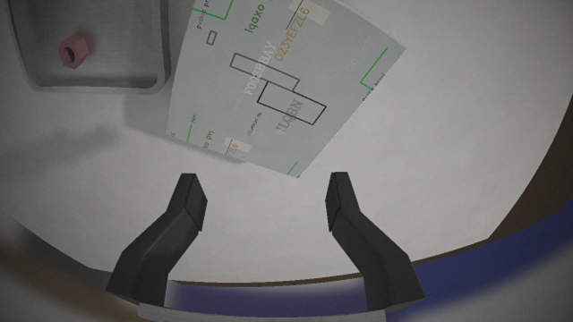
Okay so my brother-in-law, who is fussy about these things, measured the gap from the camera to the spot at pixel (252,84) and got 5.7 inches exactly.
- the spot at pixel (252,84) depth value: 5.7 inches.
